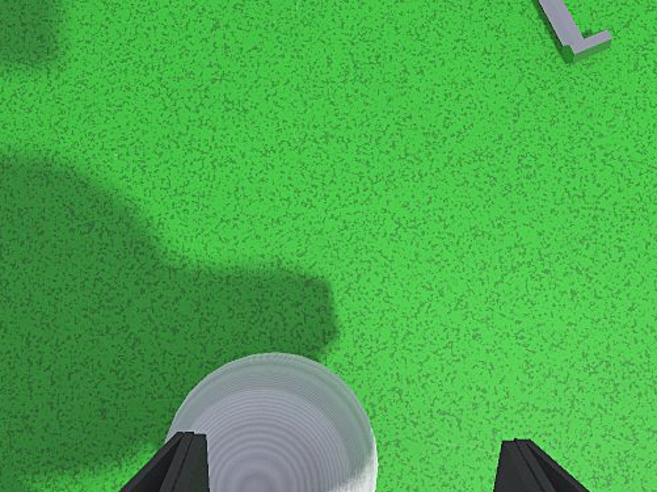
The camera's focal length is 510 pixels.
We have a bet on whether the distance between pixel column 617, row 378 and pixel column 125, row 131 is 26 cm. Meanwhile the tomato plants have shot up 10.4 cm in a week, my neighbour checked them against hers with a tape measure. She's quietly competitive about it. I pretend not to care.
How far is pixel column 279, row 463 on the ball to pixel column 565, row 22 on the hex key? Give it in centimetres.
17.2 cm

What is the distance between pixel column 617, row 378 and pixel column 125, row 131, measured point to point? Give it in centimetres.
18.8 cm

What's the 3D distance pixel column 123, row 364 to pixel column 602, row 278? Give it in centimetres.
16.4 cm

